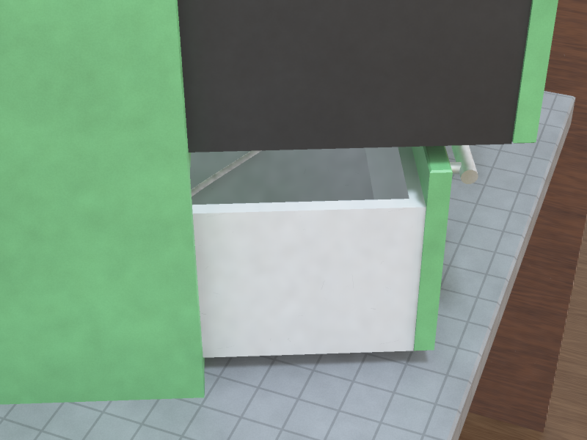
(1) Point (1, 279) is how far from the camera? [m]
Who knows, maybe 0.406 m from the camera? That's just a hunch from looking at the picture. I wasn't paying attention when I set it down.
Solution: 0.575 m
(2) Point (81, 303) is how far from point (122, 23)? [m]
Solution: 0.171 m
